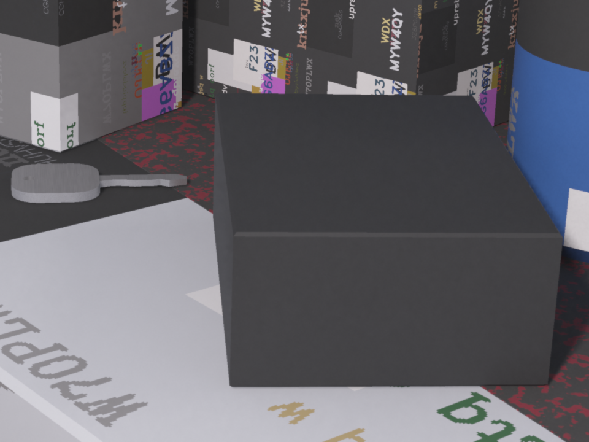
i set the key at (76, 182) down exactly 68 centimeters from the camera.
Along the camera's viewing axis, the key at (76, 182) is 68 centimeters out.
